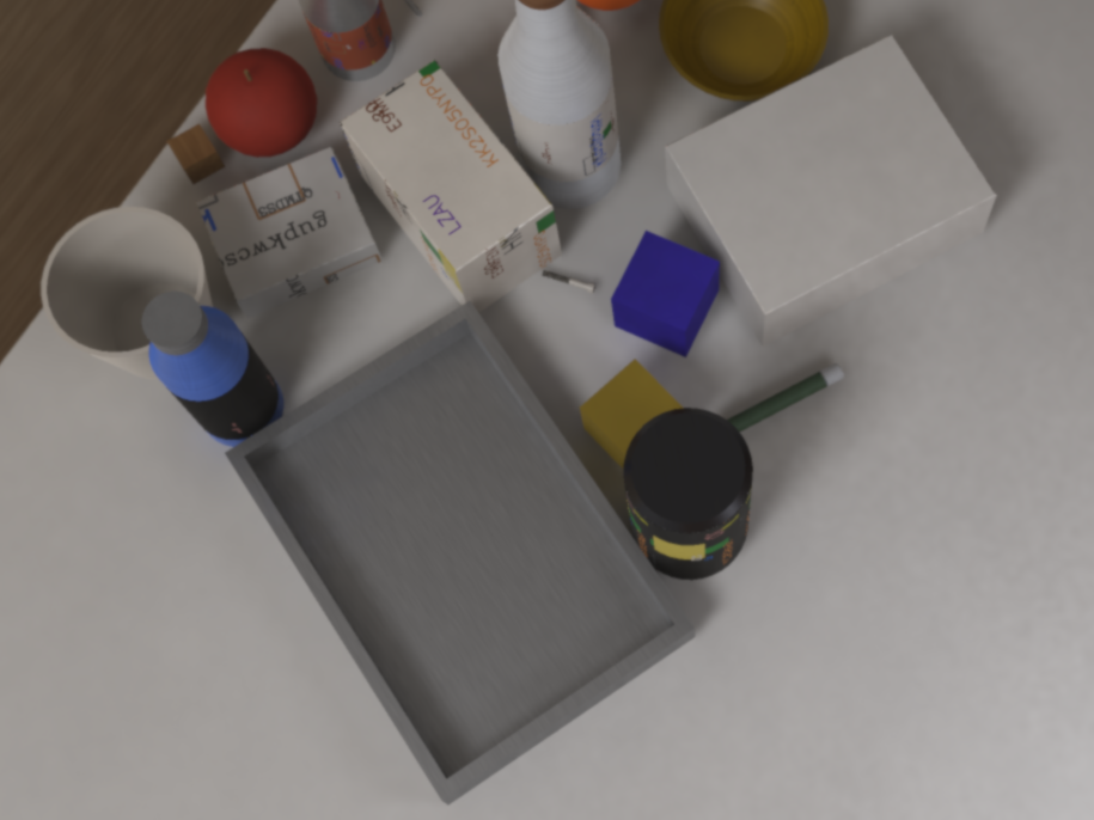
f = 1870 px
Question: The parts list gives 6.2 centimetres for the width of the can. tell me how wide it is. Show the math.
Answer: True size = 6.2 cm (your figure)
There's nothing to calculate: the width is 6.2 cm.
